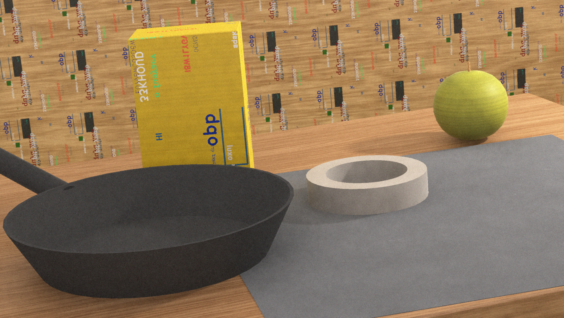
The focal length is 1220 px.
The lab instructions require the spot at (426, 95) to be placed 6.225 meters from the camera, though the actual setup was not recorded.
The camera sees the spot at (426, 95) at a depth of 4.314 meters.
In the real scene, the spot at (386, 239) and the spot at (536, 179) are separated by 0.203 meters, point to point.
